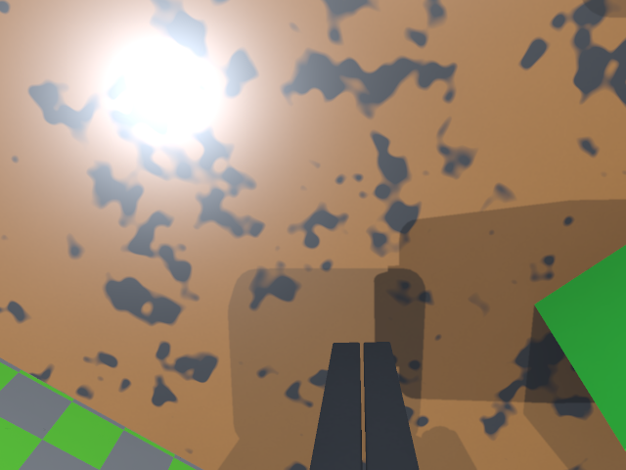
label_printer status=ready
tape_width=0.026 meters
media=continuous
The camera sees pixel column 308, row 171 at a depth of 0.13 meters.
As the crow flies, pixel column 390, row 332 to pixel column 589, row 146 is 0.06 meters.
